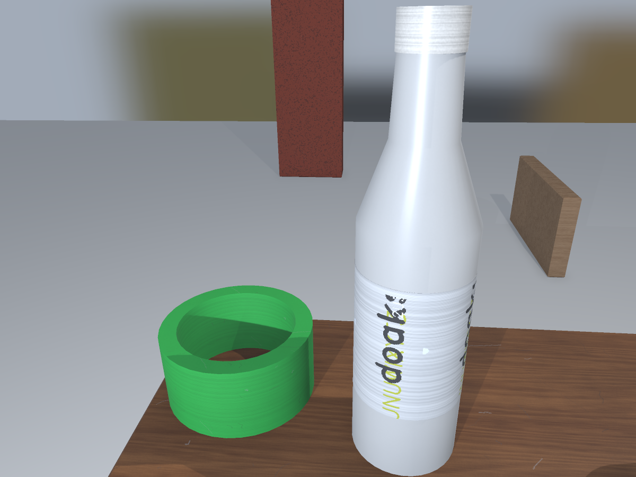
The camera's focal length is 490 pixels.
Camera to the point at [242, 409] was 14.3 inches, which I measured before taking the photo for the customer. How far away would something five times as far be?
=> 71.5 inches
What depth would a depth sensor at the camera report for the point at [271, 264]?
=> 100 inches
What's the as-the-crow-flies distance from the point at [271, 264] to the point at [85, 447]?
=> 49.5 inches
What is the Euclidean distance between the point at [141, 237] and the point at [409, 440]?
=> 109.4 inches
